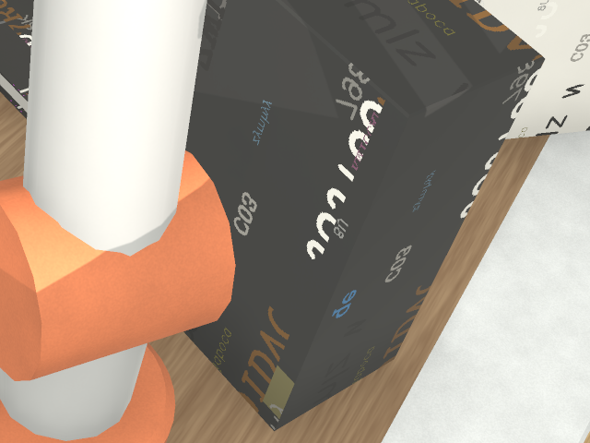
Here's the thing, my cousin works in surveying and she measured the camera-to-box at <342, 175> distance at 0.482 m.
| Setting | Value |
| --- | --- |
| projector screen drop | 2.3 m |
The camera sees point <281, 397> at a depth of 0.559 m.
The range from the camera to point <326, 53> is 0.466 m.
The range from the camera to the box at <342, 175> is 0.482 m.
